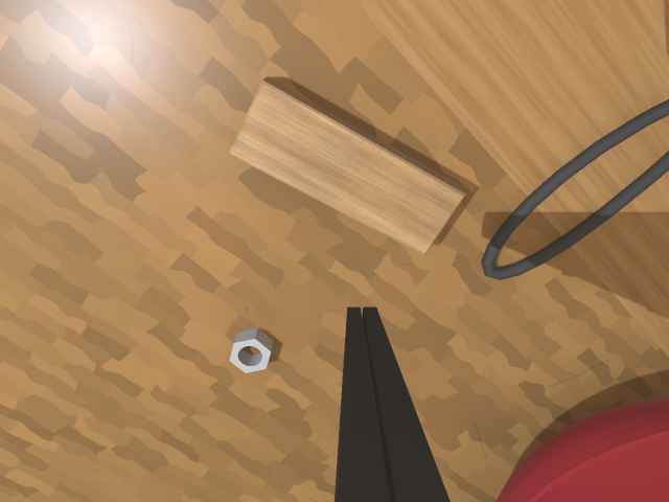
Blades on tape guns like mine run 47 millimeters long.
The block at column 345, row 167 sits 209 millimeters from the camera.
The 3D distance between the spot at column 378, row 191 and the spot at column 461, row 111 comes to 51 millimeters.
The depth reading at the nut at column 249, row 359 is 263 millimeters.
